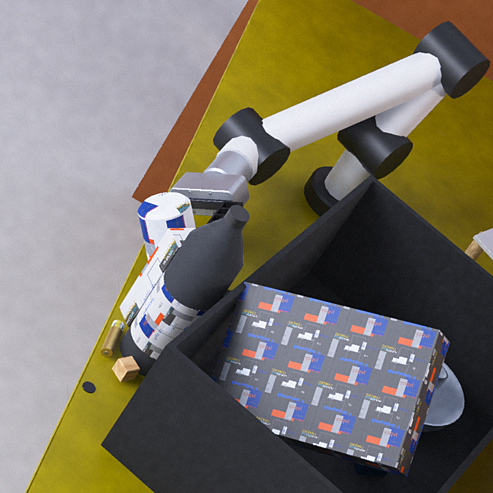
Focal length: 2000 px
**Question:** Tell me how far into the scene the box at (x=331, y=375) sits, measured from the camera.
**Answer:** Along the camera's viewing axis, the box at (x=331, y=375) is 2.68 meters out.

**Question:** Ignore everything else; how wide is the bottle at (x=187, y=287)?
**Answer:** The width of the bottle at (x=187, y=287) is 0.08 meters.

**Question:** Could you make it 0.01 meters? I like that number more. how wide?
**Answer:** Width-wise, the bottle at (x=187, y=287) comes in at 0.08 meters.

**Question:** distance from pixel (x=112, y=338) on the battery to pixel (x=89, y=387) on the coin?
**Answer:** Going straight from pixel (x=112, y=338) on the battery to pixel (x=89, y=387) on the coin covers 0.1 meters.

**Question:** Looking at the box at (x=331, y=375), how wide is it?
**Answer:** For the box at (x=331, y=375), the width is 0.2 meters.

